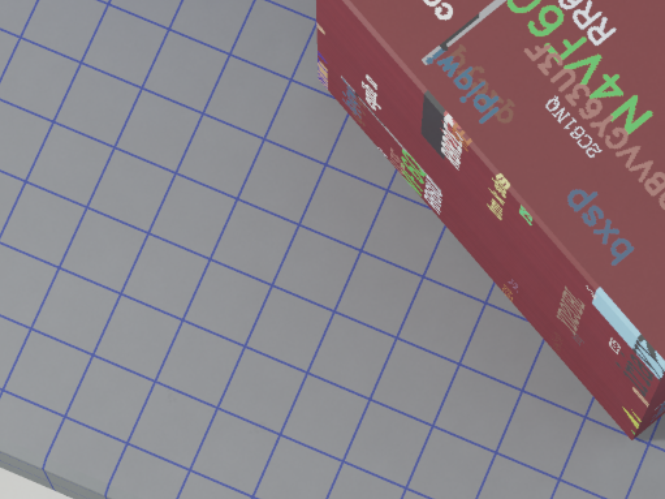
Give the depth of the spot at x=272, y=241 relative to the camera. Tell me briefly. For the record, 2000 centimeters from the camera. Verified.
That 2000 centimeters doesn't fit this picture. I'd estimate 64 centimeters.

